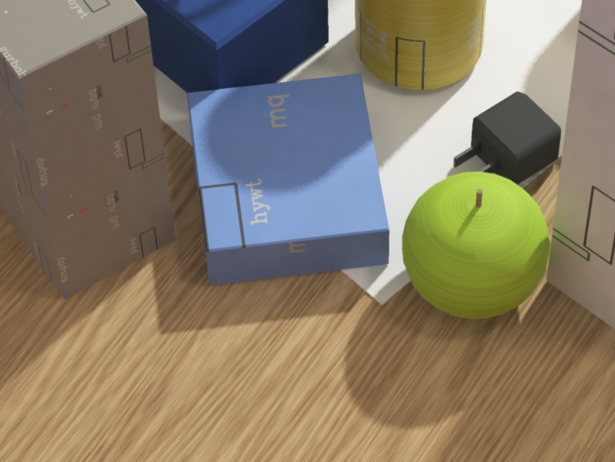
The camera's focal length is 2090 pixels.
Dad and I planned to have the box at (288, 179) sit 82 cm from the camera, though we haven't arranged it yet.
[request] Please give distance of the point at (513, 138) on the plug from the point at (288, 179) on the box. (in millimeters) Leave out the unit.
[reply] 104
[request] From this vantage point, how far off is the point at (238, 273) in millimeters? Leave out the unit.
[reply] 921
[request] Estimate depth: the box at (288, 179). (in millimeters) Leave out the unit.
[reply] 925
